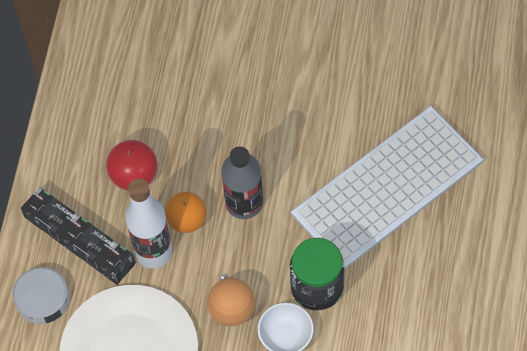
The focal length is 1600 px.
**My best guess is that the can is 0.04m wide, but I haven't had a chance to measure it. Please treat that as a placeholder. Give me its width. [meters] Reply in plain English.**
The span of the can from edge to edge is 0.08m.

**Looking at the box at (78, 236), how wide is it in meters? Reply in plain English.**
The width across the box at (78, 236) works out to 0.05m.

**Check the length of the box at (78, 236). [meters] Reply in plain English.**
The longest visible dimension of the box at (78, 236) is 0.2m.

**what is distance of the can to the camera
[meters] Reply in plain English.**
The can sits 2.48m from the camera.

